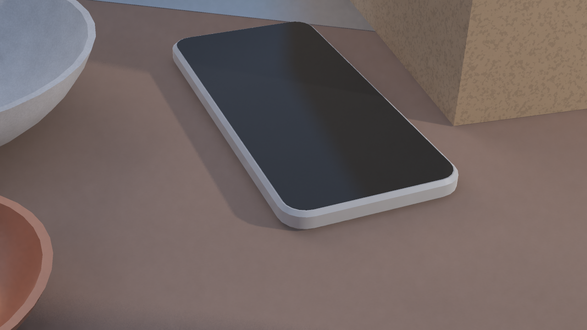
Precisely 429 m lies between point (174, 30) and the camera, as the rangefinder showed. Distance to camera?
Roughly 429 mm. The 429 m figure must have the wrong number or unit.
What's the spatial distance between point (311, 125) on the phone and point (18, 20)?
144 mm
